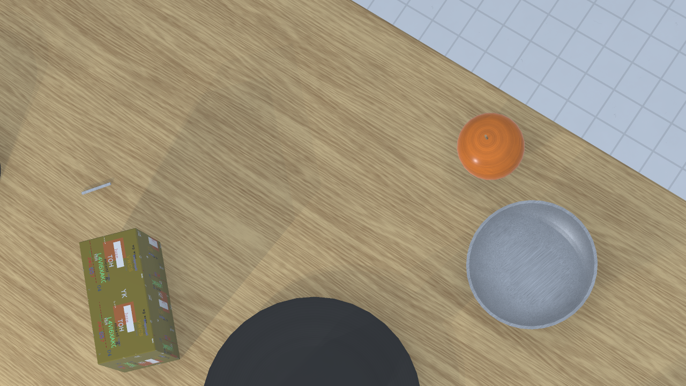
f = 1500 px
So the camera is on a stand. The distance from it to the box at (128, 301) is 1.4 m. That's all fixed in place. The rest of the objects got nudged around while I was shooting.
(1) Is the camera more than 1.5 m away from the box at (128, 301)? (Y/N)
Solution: N.
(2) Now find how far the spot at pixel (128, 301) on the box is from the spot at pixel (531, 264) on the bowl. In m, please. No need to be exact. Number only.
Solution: 0.4
